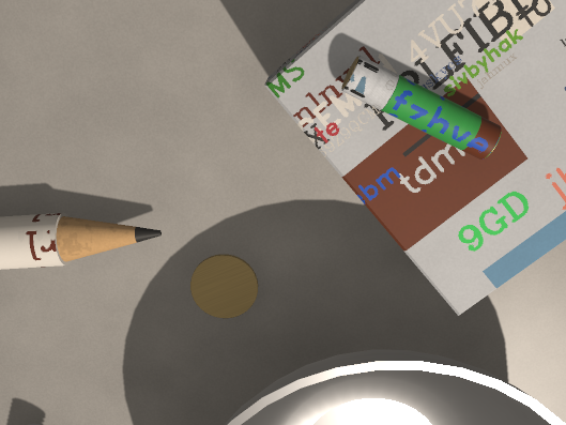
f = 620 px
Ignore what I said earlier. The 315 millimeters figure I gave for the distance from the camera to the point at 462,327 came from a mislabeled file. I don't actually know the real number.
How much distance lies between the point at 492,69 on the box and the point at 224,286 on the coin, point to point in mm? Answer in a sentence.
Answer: It's about 119 millimeters.
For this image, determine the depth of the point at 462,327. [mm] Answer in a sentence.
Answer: I'd say 237 millimeters.
